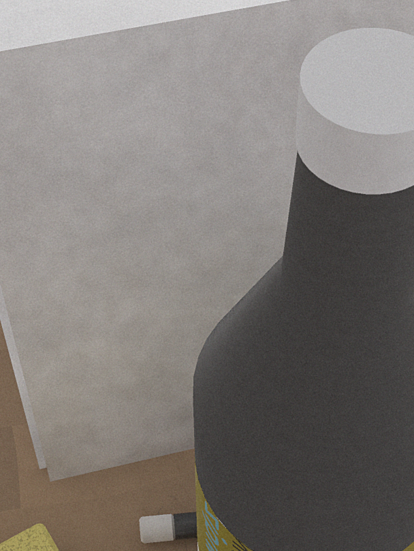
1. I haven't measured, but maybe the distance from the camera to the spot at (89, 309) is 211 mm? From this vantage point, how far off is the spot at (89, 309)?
414 mm
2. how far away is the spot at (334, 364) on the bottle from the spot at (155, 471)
252 mm
